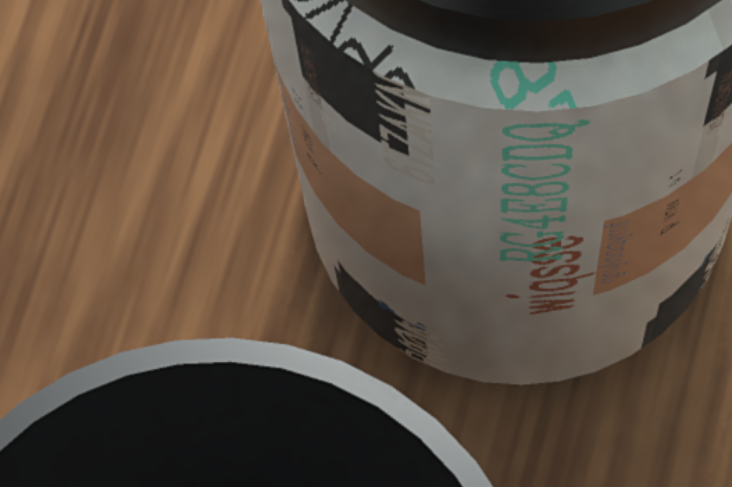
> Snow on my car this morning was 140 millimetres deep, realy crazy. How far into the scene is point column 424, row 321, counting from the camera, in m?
0.343 m
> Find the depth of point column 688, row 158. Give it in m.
0.286 m
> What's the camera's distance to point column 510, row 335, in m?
0.339 m
